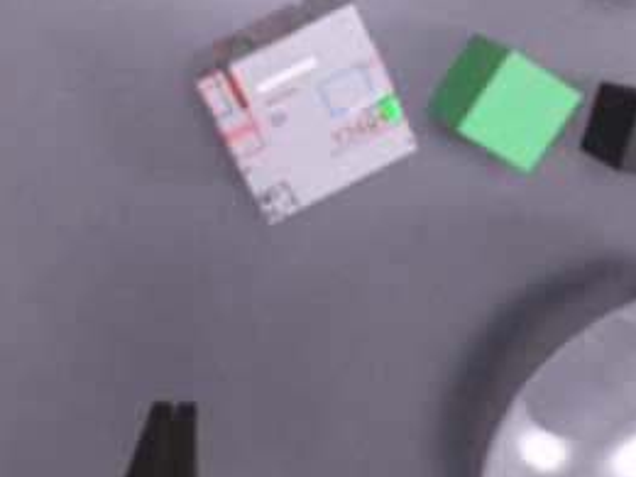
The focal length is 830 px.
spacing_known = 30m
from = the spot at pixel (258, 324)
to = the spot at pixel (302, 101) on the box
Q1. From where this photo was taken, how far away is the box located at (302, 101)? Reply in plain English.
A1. Close to 0.319m.

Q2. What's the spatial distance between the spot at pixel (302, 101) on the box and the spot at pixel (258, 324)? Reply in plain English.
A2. That 30m doesn't fit this picture. I'd estimate 0.134m.

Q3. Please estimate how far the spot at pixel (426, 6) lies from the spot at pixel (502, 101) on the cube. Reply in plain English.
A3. Approximately 0.056m.

